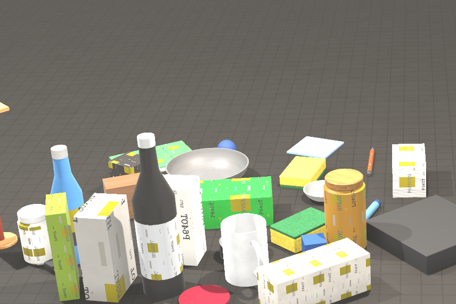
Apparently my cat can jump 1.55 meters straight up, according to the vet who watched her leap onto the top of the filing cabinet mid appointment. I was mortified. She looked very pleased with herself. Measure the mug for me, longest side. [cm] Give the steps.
Distance from the camera ≈ 201.5 cm
Endpoints: (242, 213), (247, 286)
Size in pixels = √((247 - 242)² + (286 - 213)²) = 73 px
Focal length ≈ 1110 px
Physical size = distance from the camera · size in pixels / focal length = 201.5 · 73 / 1110 = 13.3 cm
